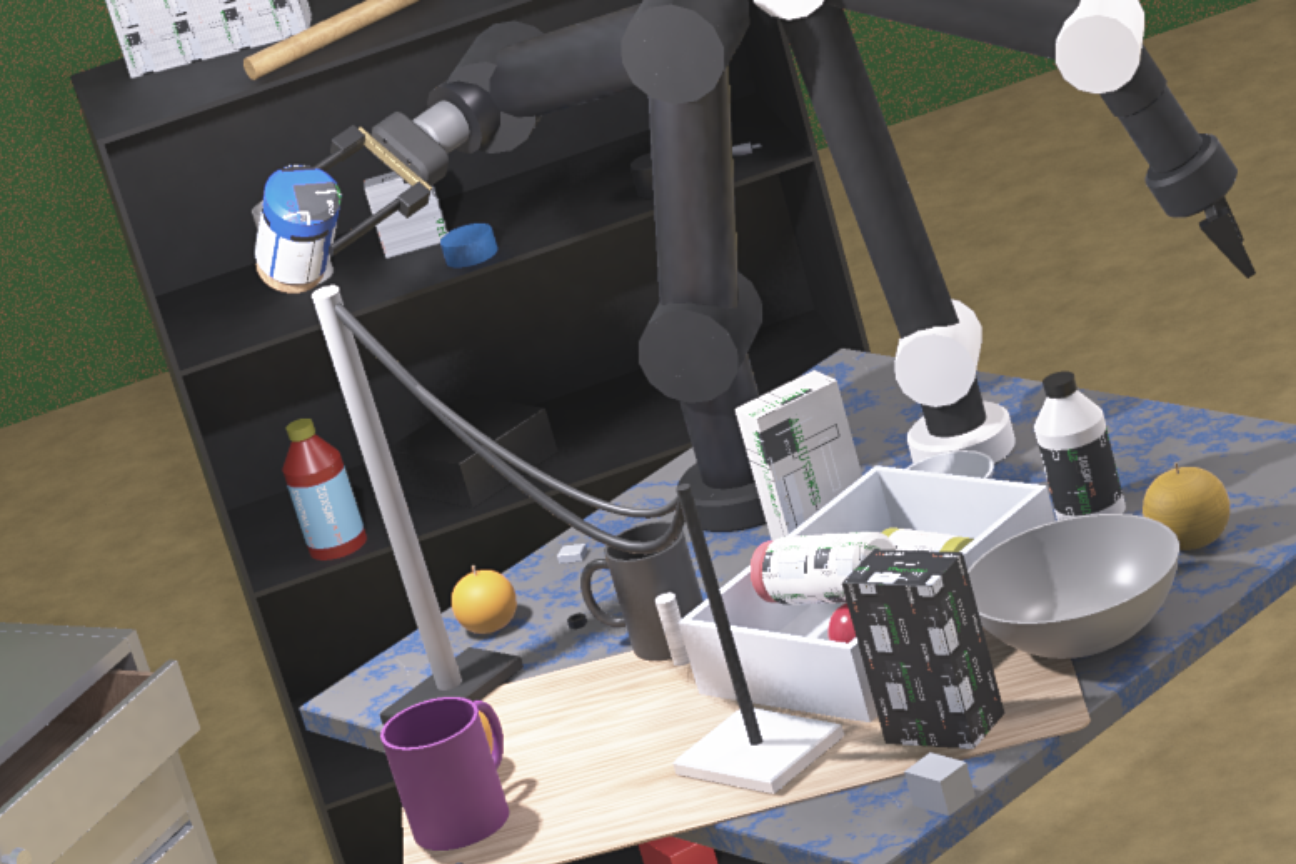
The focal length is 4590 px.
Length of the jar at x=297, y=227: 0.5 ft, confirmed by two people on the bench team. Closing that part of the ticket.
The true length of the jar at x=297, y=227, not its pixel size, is 0.5 ft.
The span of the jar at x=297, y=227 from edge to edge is 0.3 ft.
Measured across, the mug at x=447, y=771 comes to 0.4 ft.
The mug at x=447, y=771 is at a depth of 15.3 ft.
